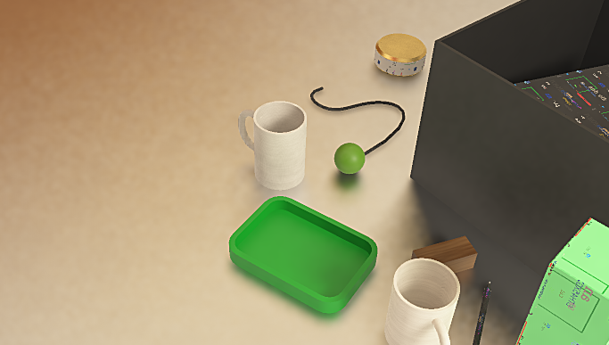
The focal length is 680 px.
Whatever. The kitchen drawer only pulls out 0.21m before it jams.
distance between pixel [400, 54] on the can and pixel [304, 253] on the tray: 0.426m
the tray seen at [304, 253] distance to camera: 0.833m
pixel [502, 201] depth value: 0.818m
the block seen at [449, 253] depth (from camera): 0.808m
